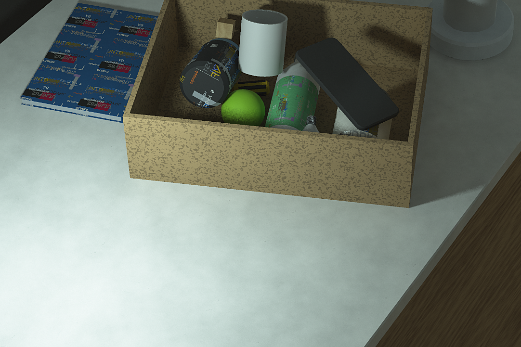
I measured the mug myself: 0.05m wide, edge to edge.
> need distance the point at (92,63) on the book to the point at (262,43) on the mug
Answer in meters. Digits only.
0.23
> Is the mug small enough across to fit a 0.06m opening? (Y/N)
Y
